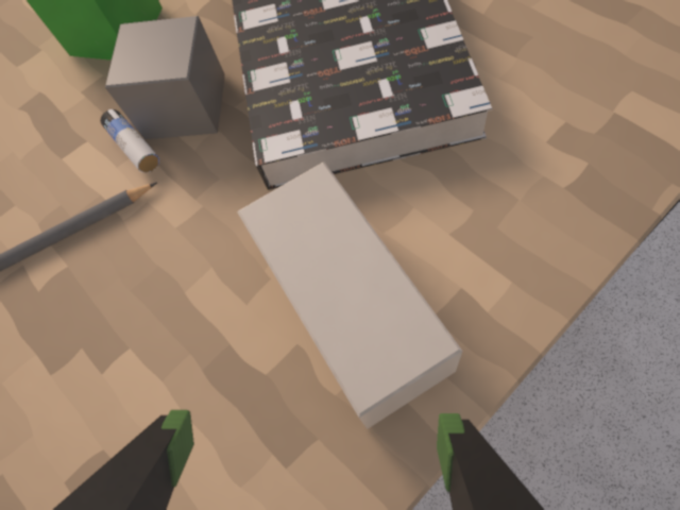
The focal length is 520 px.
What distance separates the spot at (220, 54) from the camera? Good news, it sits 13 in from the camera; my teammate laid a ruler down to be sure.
13 in.
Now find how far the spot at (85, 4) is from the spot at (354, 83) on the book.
Approximately 6.5 in.
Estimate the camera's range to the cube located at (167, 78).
Approximately 10.4 in.
